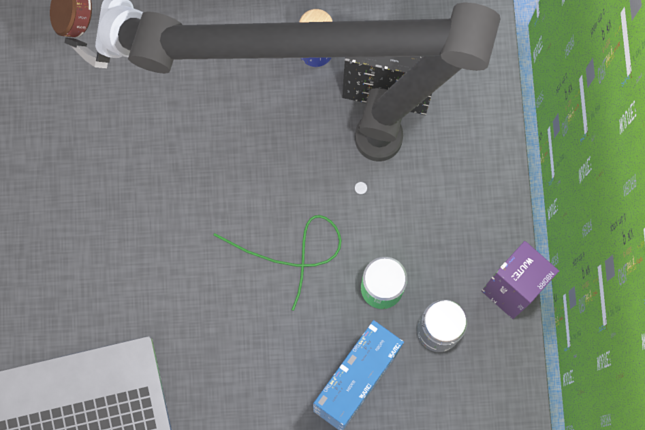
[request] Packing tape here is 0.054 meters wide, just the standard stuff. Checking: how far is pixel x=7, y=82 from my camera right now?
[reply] Maybe 2.46 meters.
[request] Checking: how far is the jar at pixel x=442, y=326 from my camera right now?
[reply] Maybe 2.24 meters.
